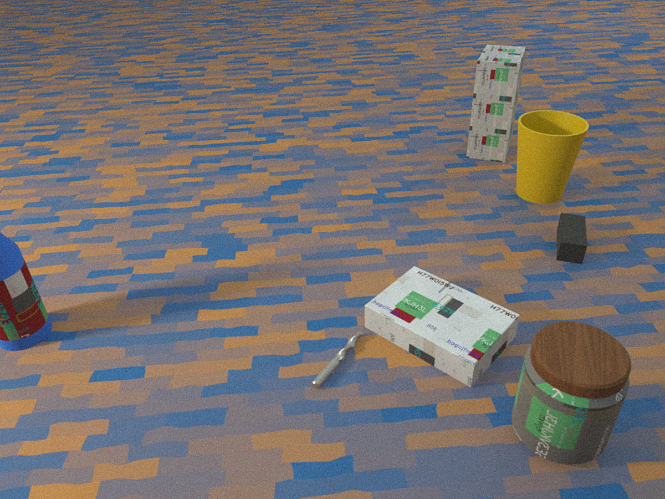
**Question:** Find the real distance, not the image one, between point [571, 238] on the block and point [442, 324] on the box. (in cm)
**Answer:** 23.7 centimeters

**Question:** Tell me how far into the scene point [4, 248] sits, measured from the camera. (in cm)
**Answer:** 54.7 centimeters

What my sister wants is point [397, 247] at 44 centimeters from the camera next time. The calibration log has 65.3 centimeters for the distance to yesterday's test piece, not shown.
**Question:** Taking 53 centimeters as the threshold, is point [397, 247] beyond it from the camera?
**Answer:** yep

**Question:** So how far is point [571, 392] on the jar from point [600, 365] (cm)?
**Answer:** 3.2 centimeters

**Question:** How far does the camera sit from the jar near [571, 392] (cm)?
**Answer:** 41.5 centimeters

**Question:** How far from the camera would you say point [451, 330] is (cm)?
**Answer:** 55.1 centimeters

